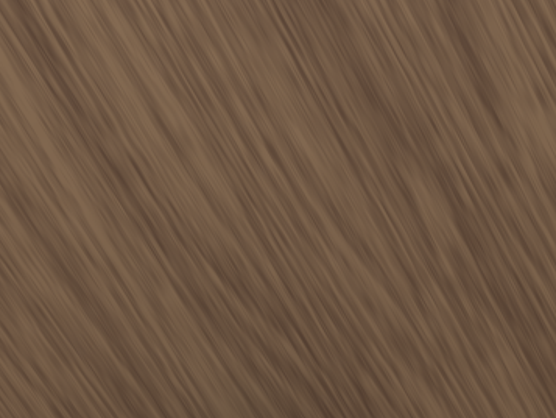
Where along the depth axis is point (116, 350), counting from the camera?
25.7 cm
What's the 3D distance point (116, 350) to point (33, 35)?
8.3 cm
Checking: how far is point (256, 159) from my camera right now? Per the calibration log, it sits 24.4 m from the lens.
Roughly 24.4 cm. The 24.4 m figure must have the wrong number or unit.
